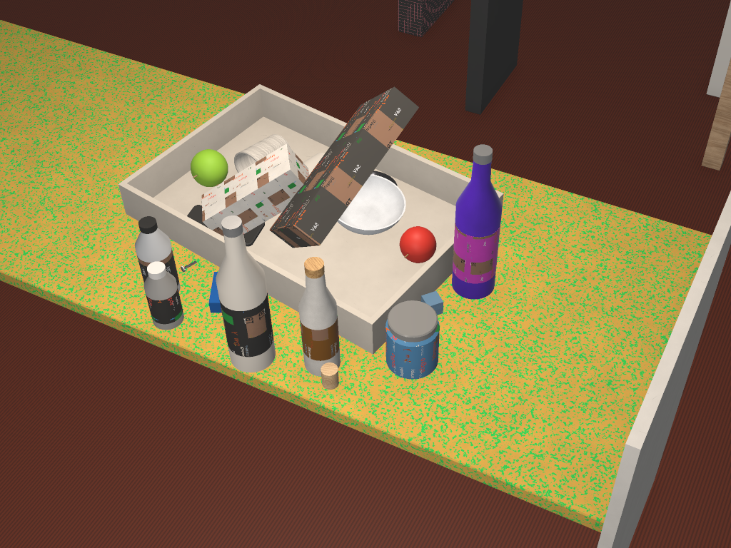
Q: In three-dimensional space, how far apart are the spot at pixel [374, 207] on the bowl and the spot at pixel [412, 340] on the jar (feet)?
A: 1.3 ft
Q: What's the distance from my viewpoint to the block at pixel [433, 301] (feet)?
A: 5.6 ft
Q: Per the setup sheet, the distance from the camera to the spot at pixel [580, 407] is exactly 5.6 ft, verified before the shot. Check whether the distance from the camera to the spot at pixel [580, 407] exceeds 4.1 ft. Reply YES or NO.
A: YES
